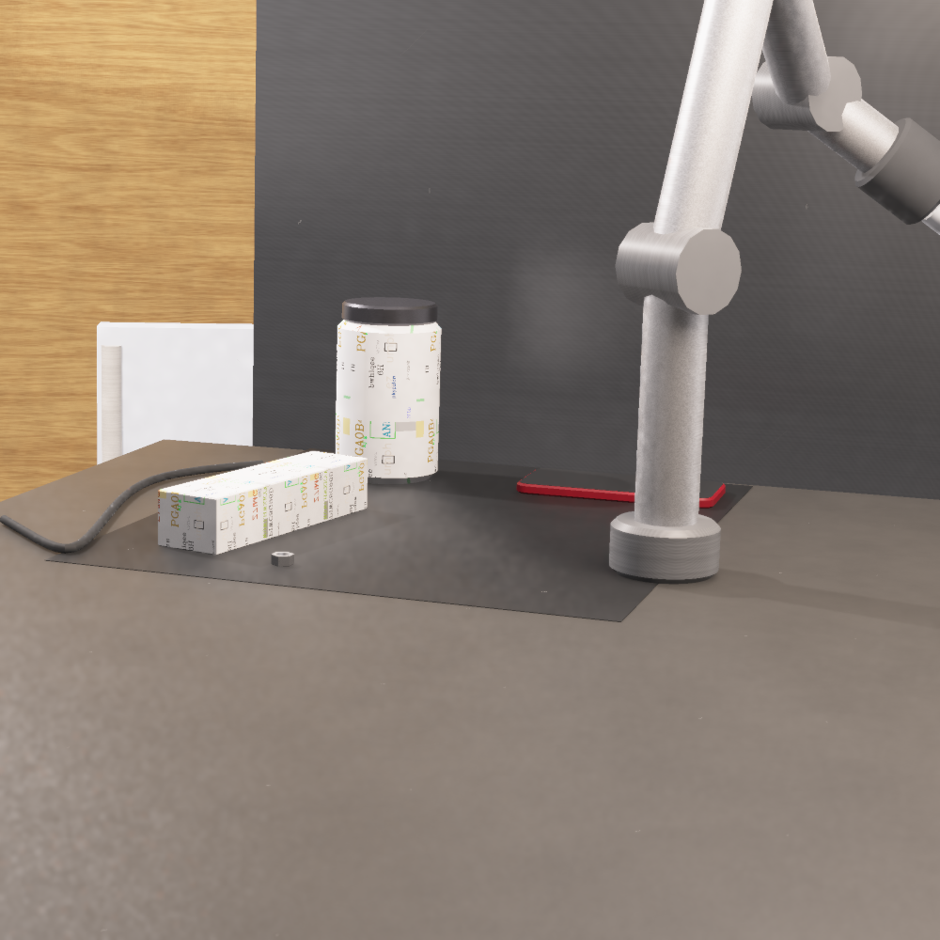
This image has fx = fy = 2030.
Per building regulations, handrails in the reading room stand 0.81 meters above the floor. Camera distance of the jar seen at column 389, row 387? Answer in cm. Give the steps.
Actual size ≈ 14.6 cm
Opposite edges: (386, 483), (389, 297)
Apparent size = √((389 − 386)² + (483 − 297)²) = 186 px
Distance = focal length × actual size / apparent size = 2030 × 14.6 / 186 = 159.3 cm
